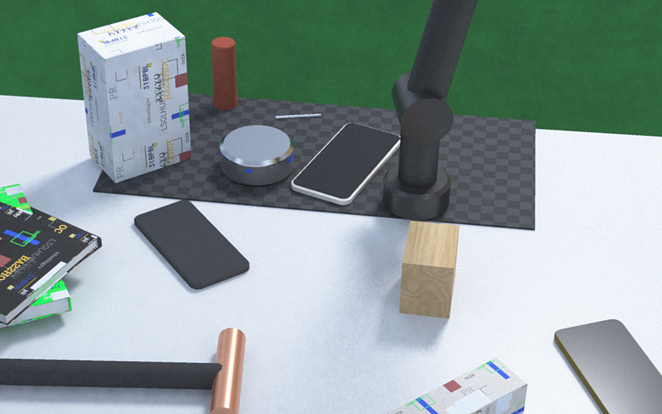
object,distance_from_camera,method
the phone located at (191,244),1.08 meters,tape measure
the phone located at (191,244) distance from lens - 1.08 meters
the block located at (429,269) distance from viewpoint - 1 meter
